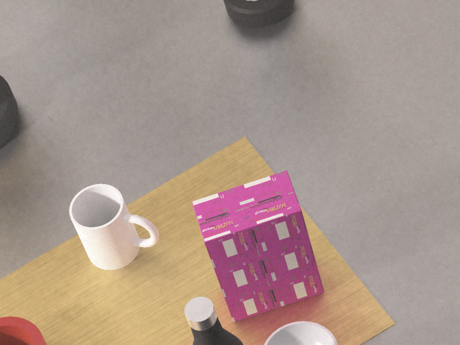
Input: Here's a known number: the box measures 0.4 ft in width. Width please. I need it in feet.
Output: From what you told me, 0.4 ft.
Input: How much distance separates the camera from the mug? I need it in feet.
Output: It's 7.4 ft away.
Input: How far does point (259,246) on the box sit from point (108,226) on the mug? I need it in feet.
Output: Straight line: 0.8 ft.
